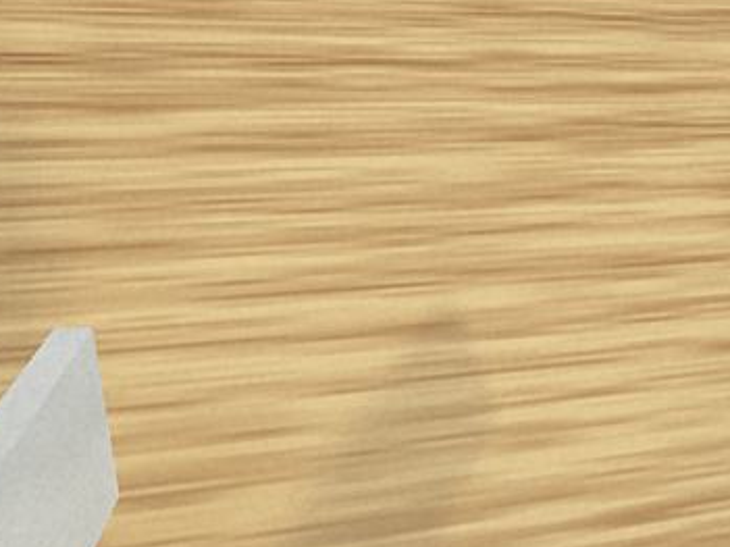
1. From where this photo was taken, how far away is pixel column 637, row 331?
roughly 17.9 cm
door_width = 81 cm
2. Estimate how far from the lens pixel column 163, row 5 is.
roughly 19.5 cm
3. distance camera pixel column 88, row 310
roughly 16.3 cm
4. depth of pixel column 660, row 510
roughly 16.3 cm
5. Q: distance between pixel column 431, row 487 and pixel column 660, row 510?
roughly 3.8 cm
